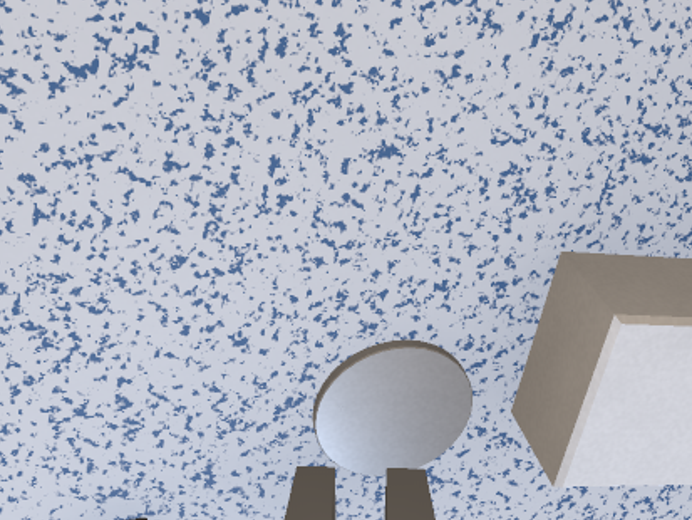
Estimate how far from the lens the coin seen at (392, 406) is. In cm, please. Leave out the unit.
13.5

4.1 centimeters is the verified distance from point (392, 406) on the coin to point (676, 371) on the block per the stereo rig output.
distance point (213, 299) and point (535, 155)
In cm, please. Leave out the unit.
4.9

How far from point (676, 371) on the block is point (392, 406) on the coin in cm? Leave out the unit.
4.1

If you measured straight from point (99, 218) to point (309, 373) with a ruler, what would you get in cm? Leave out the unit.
3.9

